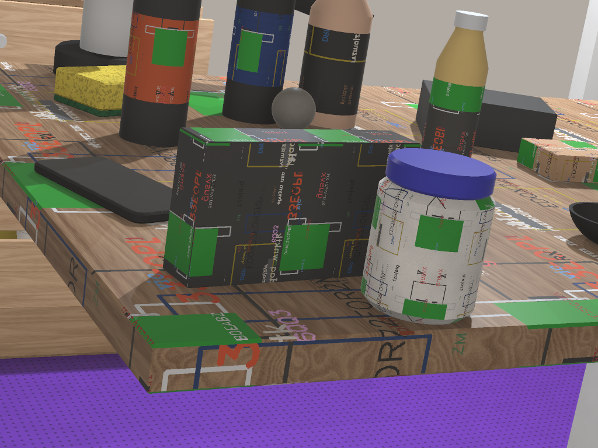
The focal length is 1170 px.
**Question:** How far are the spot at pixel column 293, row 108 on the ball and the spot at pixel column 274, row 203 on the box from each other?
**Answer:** Roughly 456 millimeters.

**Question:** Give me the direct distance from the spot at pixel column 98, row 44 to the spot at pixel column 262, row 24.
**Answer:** Somewhere around 200 millimeters.

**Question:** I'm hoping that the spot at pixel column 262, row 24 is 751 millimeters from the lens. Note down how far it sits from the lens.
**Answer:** I'd say 1184 millimeters.

